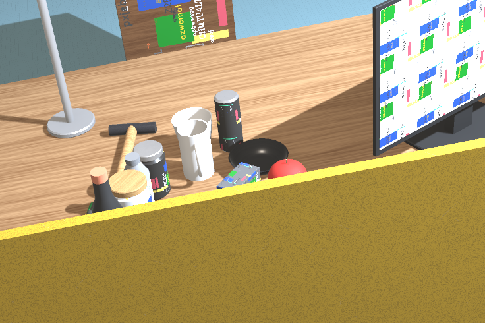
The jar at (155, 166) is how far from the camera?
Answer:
1.82 m.
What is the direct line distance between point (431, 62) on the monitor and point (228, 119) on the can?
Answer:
0.43 m.
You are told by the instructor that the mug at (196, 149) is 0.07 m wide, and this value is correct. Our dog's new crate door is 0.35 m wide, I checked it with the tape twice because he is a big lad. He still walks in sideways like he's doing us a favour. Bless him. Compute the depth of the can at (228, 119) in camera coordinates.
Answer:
2.11 m.
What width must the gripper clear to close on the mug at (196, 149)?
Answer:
0.07 m.
